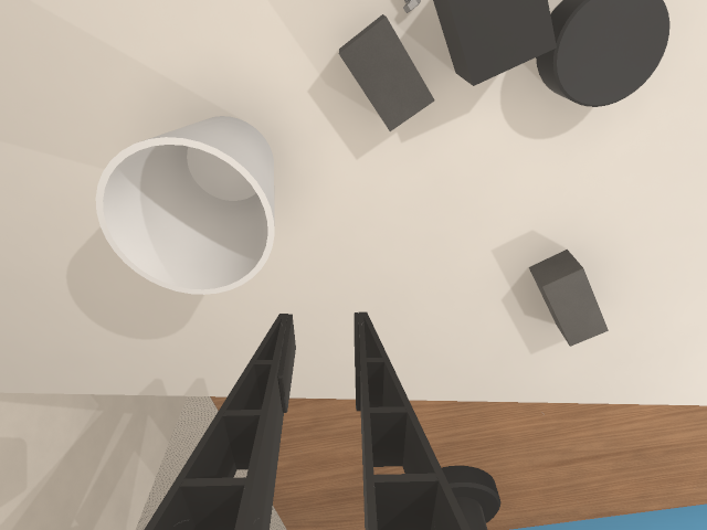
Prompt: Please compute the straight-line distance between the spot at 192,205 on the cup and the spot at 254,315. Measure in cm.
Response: 10.6 centimeters

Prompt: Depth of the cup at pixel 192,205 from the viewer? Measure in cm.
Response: Around 26 centimeters.

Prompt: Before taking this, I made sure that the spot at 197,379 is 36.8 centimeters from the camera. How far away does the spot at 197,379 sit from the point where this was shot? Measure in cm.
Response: 36.8 centimeters.

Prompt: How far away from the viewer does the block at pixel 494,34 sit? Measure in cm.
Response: That's 20 centimeters.

